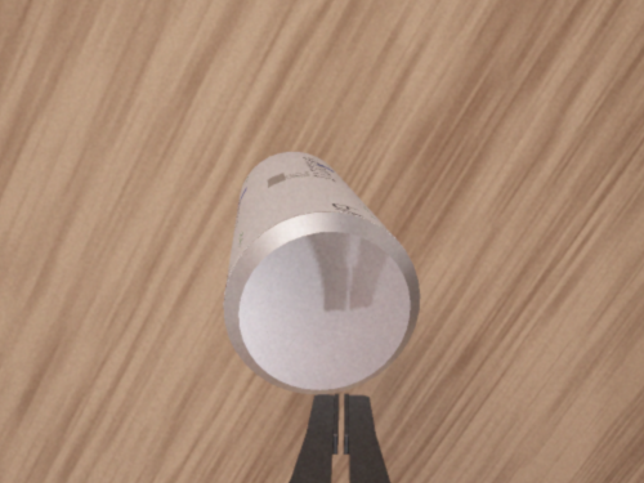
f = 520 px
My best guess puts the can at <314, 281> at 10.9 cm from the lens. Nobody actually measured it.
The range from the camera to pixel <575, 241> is 28.7 cm.
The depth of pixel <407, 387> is 30.1 cm.
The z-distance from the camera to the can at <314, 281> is 13.2 cm.
